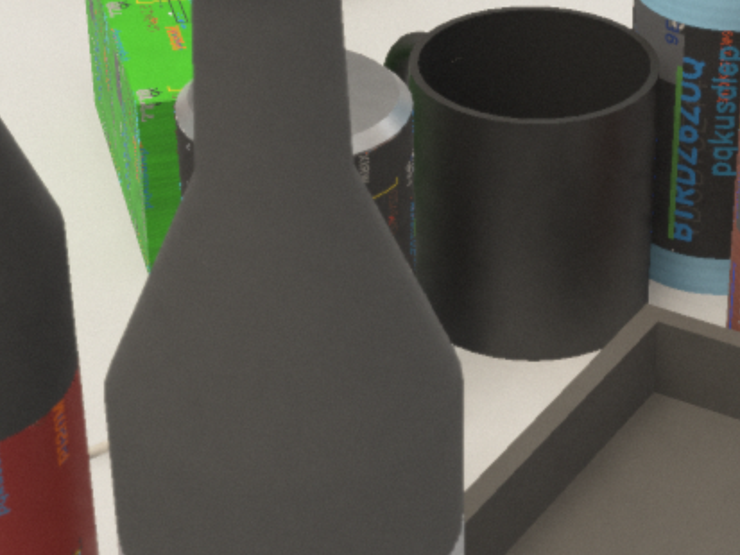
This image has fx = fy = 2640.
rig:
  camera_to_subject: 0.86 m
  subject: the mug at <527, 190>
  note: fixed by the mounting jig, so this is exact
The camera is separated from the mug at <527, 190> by 0.86 m.
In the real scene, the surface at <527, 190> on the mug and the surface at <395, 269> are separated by 0.33 m, point to point.
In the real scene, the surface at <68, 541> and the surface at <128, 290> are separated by 0.31 m, point to point.
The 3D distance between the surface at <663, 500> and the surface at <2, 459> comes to 0.28 m.
